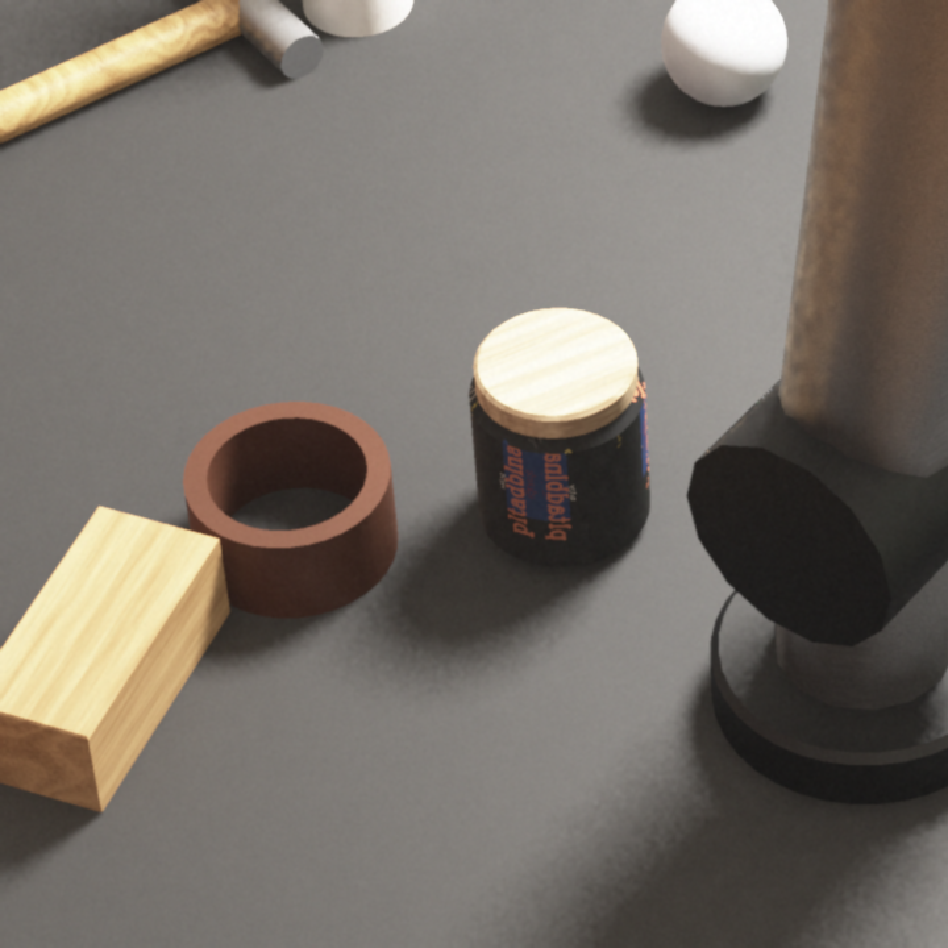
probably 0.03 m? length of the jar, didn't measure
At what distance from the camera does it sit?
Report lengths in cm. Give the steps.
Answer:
Physical size ≈ 12.2 cm
Edge pixels: (550, 310), (571, 565)
Size in the image = √((571 - 550)² + (565 - 310)²) = 256 px
Focal length ≈ 4340 px
Depth = focal length × physical size / size in the image = 4340 × 12.2 / 256 = 206.8 cm
